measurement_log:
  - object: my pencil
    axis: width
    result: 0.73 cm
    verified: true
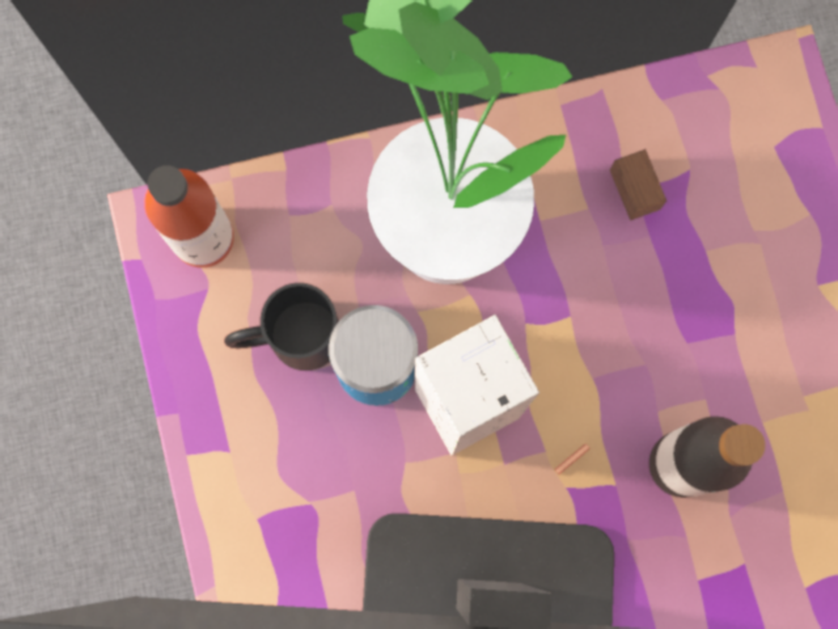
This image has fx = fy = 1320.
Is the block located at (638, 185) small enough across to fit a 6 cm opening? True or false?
True.

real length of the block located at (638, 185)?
5.5 cm.

